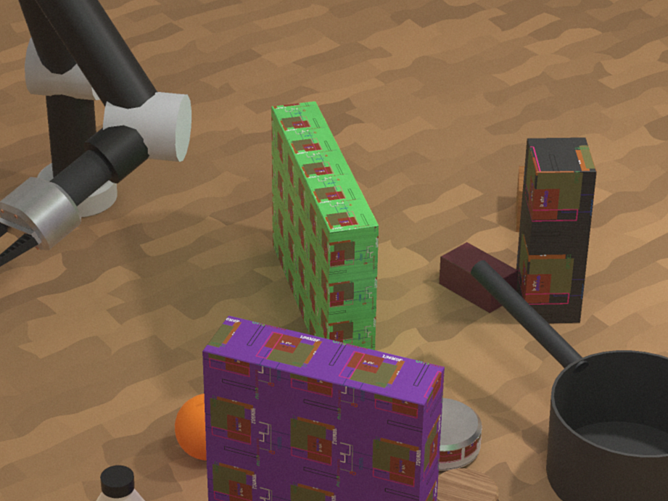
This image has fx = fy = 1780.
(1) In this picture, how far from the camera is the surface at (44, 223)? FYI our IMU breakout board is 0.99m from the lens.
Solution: 1.88m.
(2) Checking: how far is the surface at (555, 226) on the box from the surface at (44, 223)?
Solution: 0.56m.
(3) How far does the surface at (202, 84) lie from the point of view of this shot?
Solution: 2.51m.
